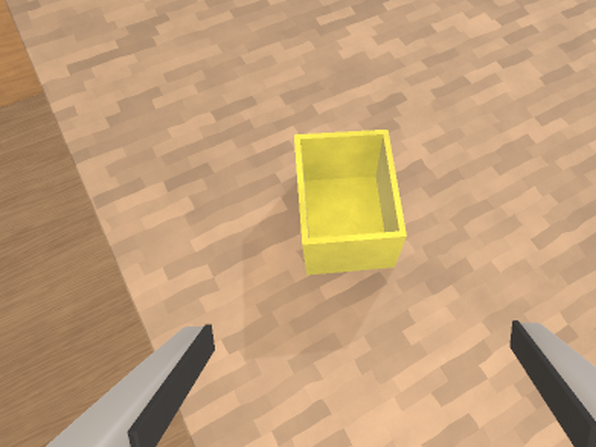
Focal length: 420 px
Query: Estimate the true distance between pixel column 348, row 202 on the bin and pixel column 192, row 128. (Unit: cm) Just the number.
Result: 18.5
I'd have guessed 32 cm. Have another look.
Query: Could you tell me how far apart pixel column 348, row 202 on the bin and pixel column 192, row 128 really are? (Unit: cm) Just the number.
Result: 18.5
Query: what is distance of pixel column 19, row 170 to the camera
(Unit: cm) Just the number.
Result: 146.3
